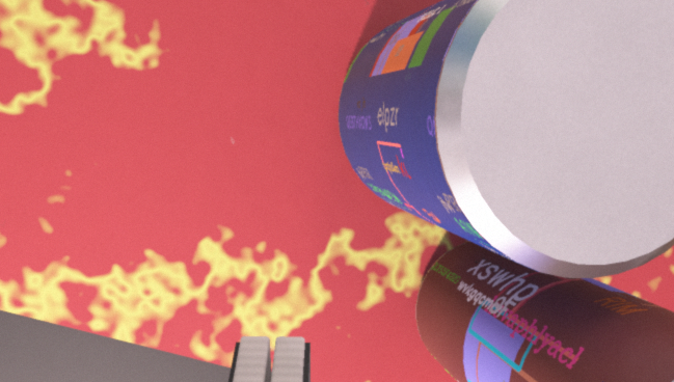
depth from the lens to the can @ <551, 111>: 14.5 cm
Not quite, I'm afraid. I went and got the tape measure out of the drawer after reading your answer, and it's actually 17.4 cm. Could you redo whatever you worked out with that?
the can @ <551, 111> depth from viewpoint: 17.4 cm
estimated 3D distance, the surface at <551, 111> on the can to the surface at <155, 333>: 19.6 cm
